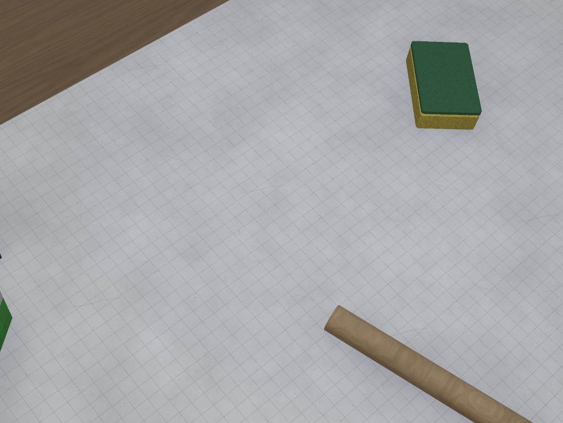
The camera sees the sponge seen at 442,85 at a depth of 83 centimeters.
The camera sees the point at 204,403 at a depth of 66.7 centimeters.
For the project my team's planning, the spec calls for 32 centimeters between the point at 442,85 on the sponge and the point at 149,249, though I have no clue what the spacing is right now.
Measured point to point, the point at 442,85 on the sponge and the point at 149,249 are 34 centimeters apart.
